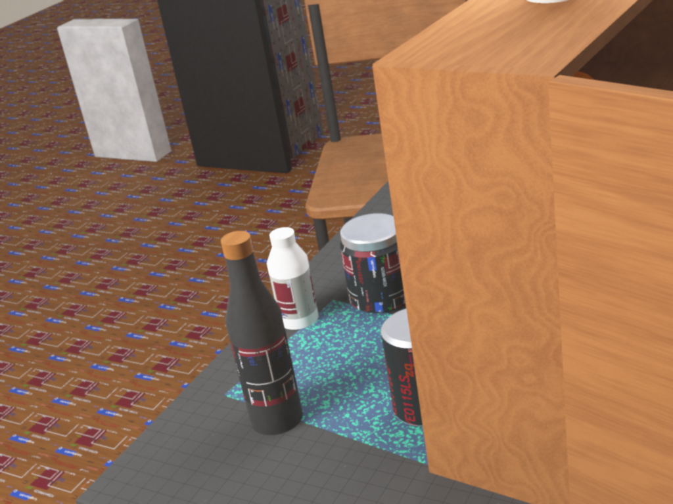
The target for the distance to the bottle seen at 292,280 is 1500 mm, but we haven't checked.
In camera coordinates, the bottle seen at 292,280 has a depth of 1218 mm.
